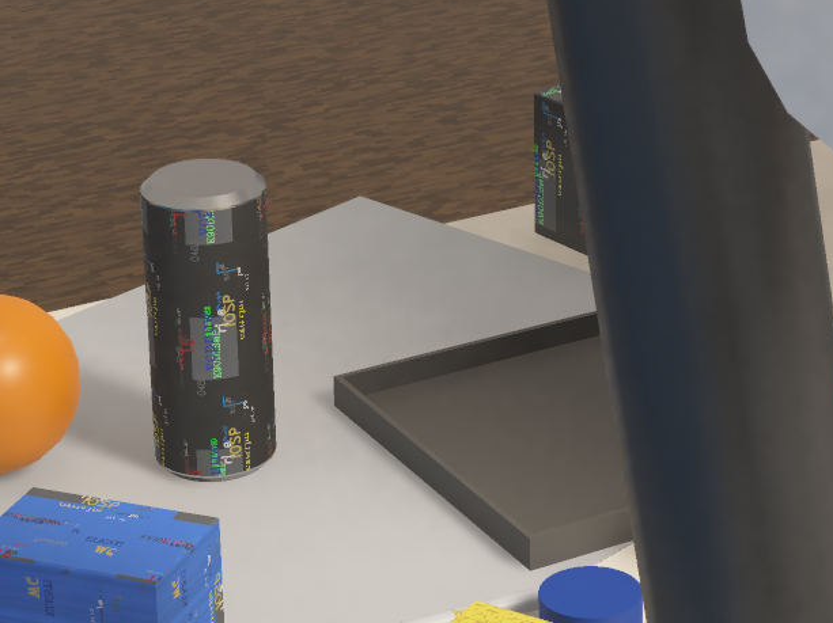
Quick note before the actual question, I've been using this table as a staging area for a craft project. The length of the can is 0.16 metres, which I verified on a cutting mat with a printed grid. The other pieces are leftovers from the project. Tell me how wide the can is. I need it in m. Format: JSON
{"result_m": 0.06}

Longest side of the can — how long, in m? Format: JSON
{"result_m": 0.16}

